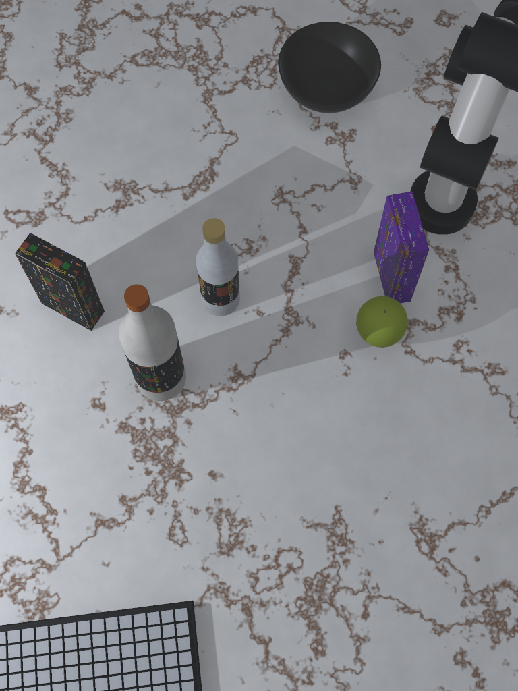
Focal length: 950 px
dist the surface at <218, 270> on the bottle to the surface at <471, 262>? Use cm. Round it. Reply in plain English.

approx 43 centimetres

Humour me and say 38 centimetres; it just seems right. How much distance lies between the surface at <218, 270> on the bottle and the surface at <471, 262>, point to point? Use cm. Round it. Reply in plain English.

About 43 centimetres, straight-line.

